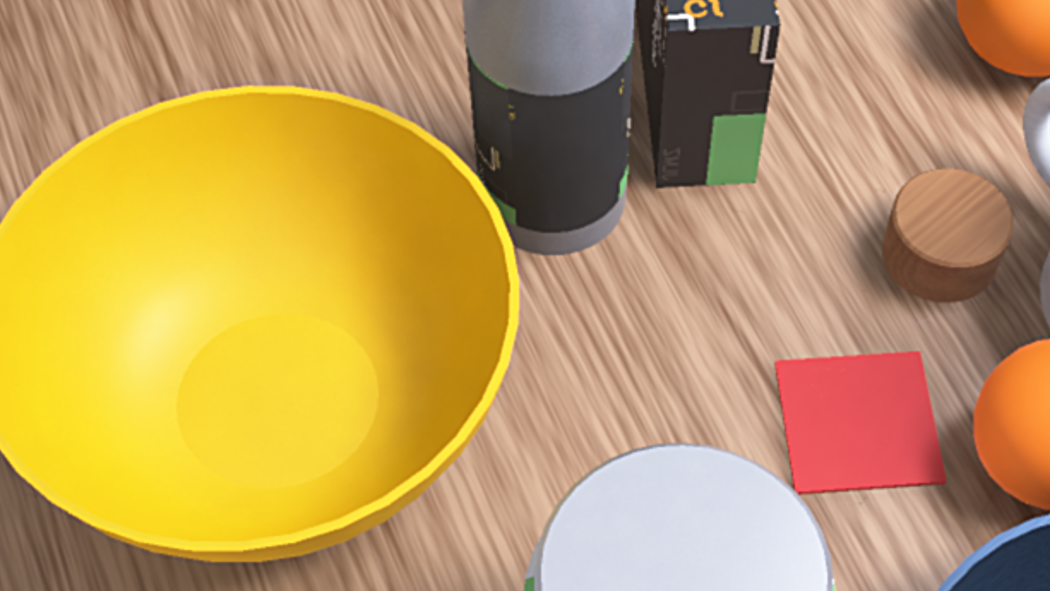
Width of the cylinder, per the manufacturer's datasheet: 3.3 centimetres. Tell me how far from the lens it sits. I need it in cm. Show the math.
Actual size = 3.3 cm (as stated)
Edge pixels: (889, 216), (1003, 254)
Size in pixels = sqrt((1003 - 889)**2 + (254 - 216)**2) = 120 px
Focal length ~ 1620 px
Distance from the camera = focal length * actual size / size in pixels = 1620 * 3.3 / 120 = 44.5 cm
